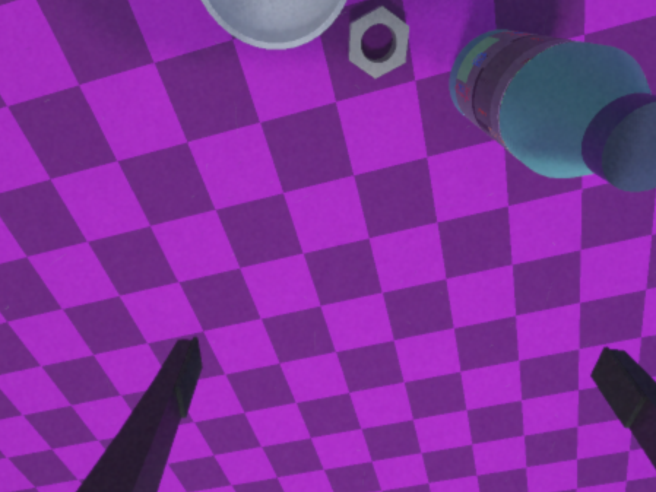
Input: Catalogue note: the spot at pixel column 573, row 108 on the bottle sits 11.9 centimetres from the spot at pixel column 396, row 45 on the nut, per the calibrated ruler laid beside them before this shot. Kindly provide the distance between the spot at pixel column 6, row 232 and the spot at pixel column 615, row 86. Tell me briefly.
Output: I get 37.5 centimetres.
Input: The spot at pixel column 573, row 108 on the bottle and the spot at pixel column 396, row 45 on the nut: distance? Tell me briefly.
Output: The answer is 11.9 centimetres.
